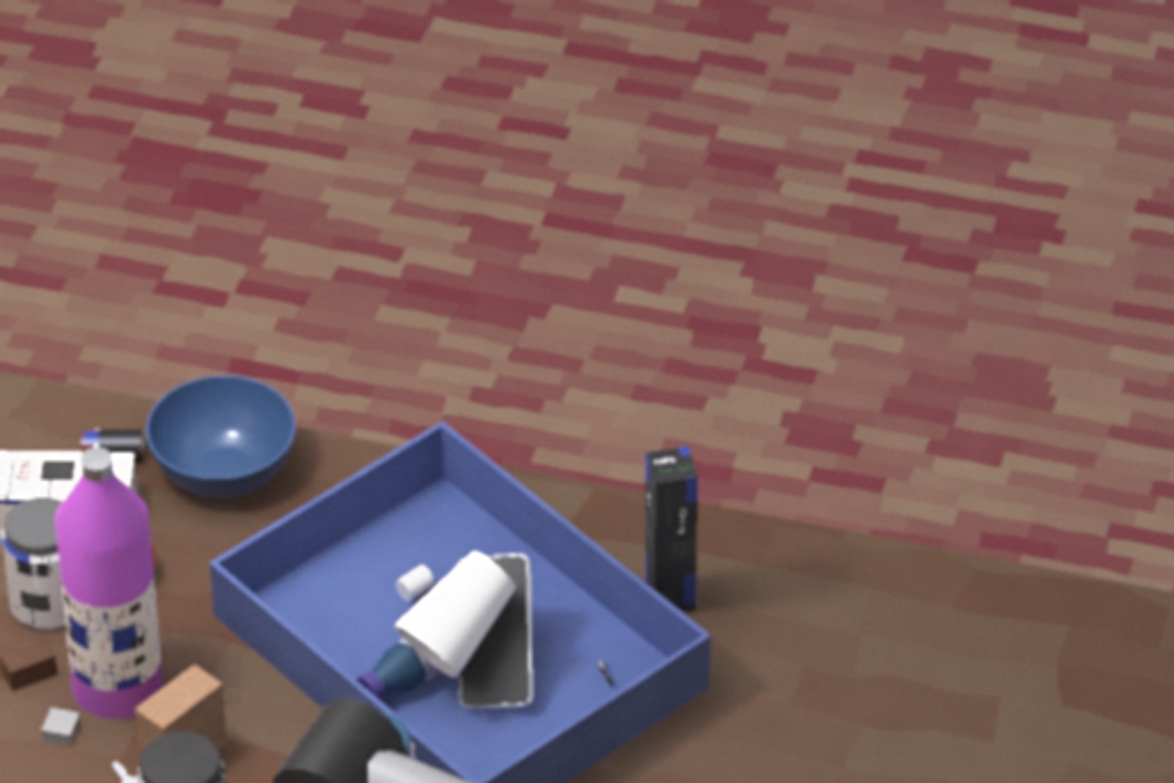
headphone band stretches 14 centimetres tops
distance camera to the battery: 545 centimetres
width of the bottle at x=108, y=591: 9 centimetres
